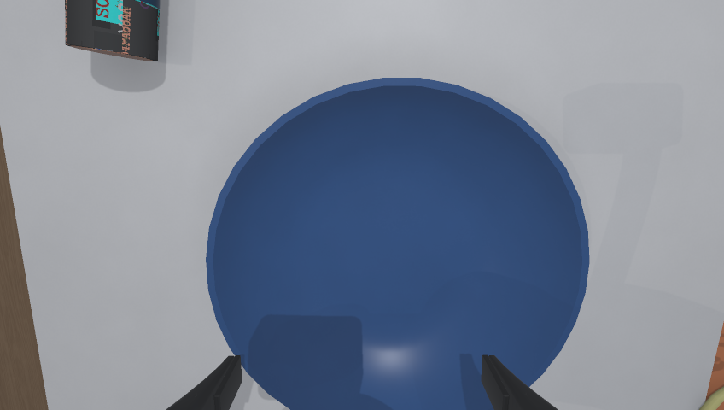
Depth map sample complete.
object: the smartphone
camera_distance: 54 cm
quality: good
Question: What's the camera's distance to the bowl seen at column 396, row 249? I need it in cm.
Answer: 20.2 cm

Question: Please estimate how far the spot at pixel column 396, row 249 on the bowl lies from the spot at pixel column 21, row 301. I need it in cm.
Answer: 130.7 cm

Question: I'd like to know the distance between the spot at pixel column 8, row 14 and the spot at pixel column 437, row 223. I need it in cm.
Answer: 21.8 cm

